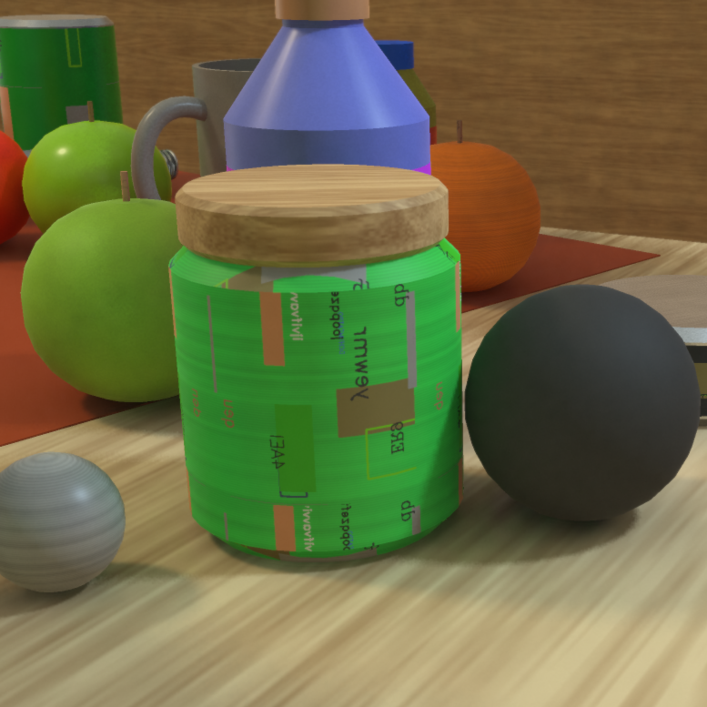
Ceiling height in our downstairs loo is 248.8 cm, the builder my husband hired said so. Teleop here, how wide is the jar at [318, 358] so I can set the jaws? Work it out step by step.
Distance from the camera ≈ 35.9 cm
Endpoints: (177, 365), (462, 361)
Apparent span = √((462 − 177)² + (365 − 361)²) = 285 px
Focal length ≈ 1340 px
Physical span = distance from the camera × apparent span / focal length = 35.9 × 285 / 1340 = 7.6 cm
